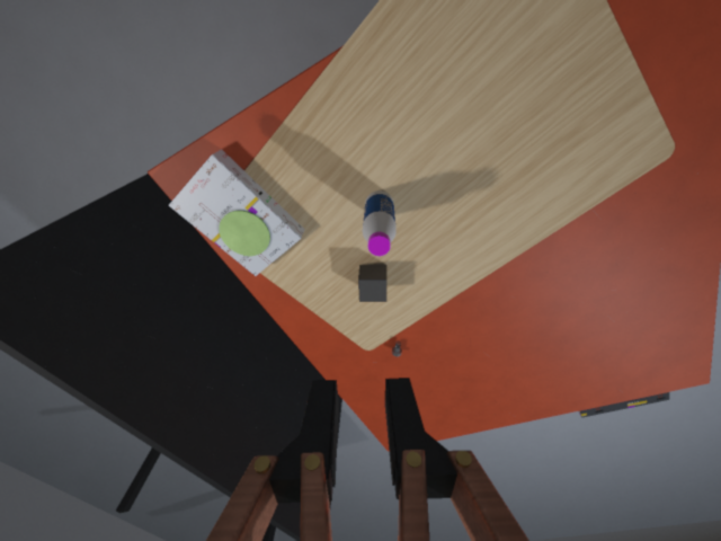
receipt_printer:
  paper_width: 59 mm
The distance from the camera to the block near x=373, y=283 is 572 mm.
